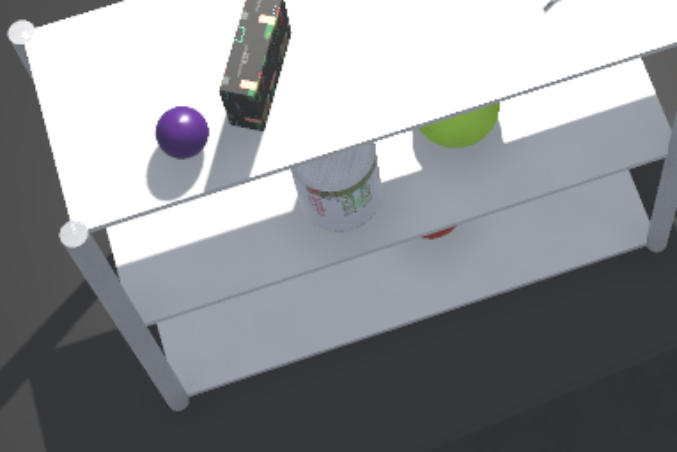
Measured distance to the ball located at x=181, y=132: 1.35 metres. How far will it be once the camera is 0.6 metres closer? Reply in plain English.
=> That would be 0.75 metres.
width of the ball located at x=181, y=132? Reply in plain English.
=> The width of the ball located at x=181, y=132 is 0.04 metres.
